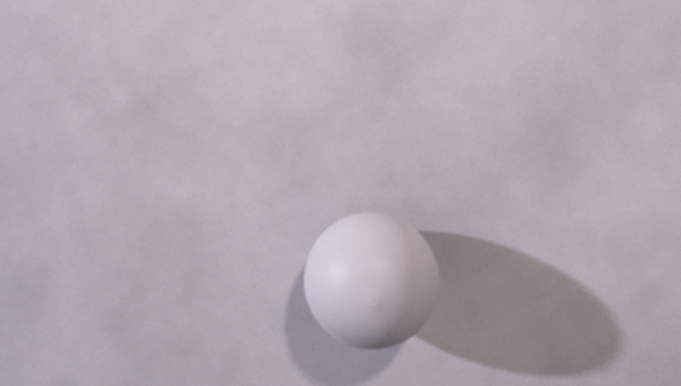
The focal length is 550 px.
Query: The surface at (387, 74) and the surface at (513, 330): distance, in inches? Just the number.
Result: 5.3
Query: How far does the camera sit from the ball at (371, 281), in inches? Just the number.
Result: 8.1
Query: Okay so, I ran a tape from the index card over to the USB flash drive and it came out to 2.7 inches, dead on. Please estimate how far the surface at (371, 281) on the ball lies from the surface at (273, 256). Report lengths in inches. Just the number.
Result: 2.8
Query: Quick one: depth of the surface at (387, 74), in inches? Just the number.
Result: 9.9
